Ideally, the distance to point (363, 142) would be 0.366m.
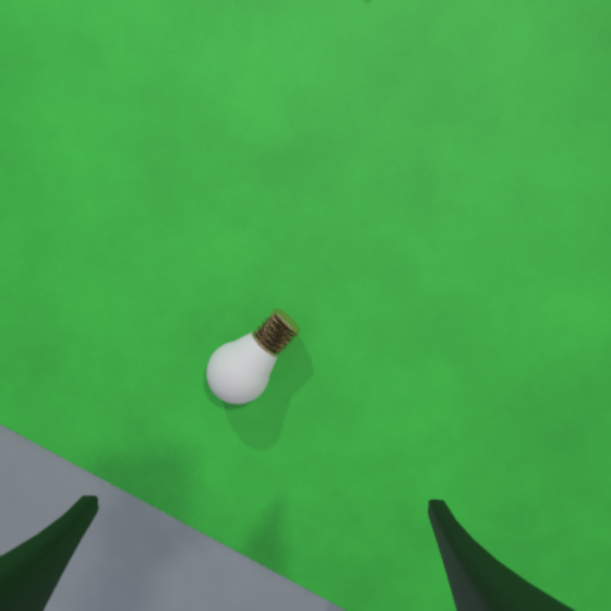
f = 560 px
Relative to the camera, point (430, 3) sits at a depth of 0.25m.
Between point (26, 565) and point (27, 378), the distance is 0.219m.
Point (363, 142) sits 0.262m from the camera.
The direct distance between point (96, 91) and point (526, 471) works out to 0.285m.
